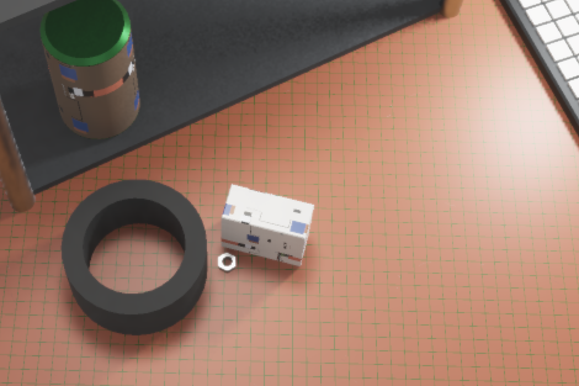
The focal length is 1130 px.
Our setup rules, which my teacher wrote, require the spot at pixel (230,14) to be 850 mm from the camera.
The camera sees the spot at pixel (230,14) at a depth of 968 mm.
